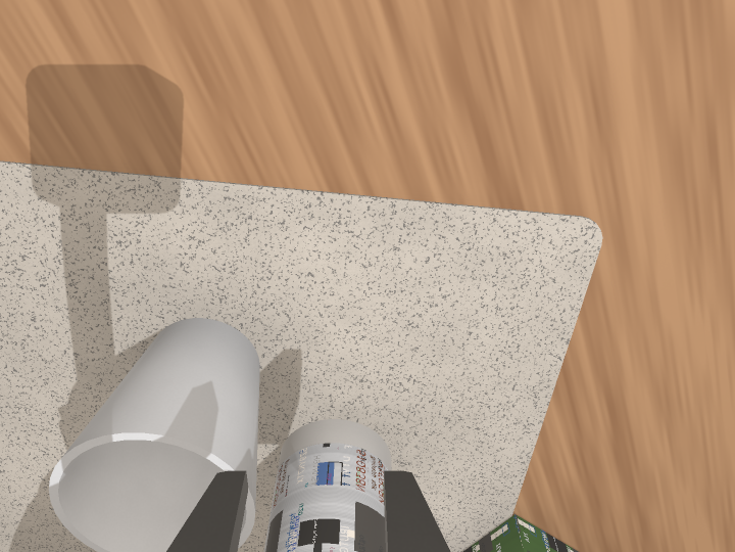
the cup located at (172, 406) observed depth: 204 millimeters
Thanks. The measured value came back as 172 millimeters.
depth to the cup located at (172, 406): 172 millimeters
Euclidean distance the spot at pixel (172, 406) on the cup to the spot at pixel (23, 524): 163 millimeters
